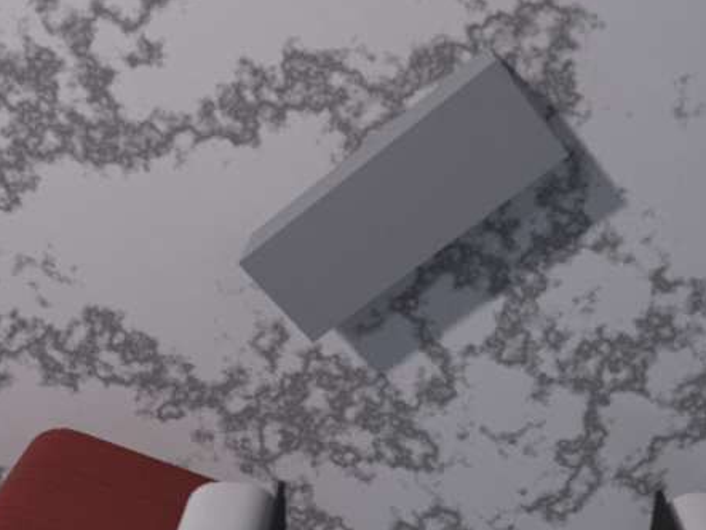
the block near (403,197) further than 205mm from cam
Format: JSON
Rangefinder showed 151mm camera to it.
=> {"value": false}
